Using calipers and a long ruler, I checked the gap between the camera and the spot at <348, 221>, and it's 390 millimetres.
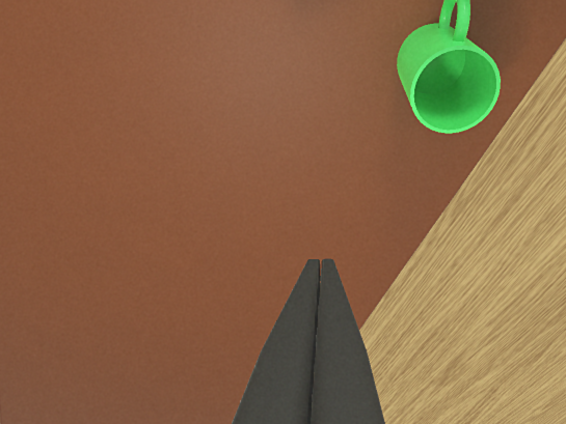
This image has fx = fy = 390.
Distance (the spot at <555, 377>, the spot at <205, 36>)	1898 millimetres
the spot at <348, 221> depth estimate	390 millimetres
